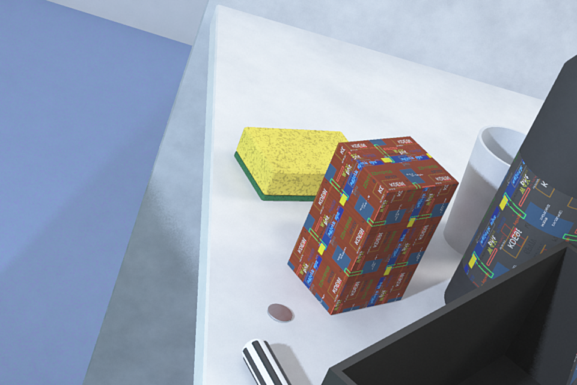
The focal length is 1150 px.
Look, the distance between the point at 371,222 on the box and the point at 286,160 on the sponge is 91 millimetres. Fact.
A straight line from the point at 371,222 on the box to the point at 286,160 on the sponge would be 91 millimetres long.
